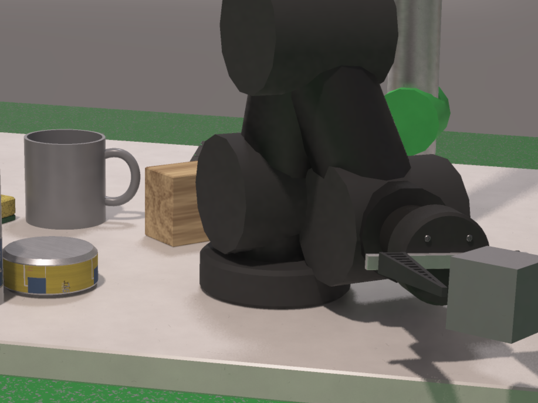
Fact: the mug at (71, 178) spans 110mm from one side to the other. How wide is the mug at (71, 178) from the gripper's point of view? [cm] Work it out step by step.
True size = 11.0 cm (your figure)
There's nothing to calculate: the width is 11.0 cm.
